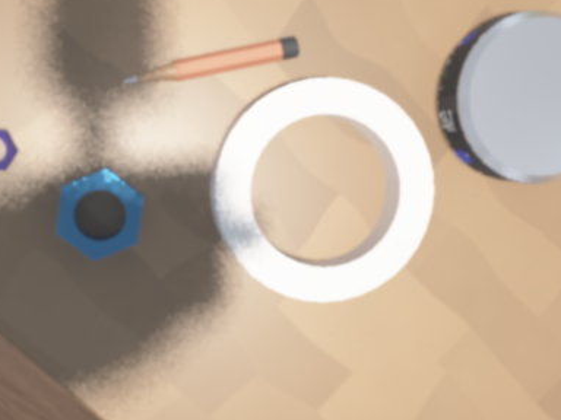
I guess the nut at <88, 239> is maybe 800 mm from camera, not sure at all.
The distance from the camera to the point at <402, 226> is 410 mm.
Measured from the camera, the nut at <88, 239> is 385 mm away.
